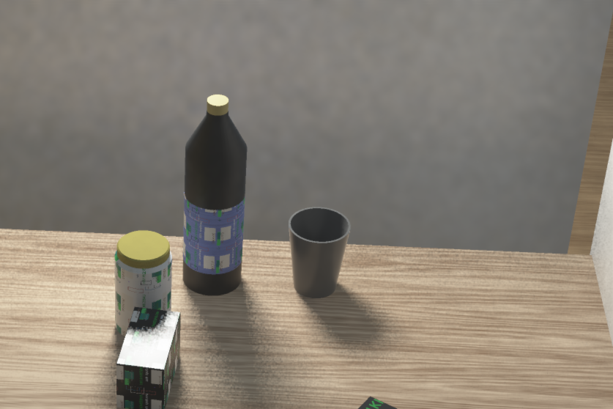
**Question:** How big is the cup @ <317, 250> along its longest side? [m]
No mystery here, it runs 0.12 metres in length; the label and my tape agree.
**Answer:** 0.12 metres

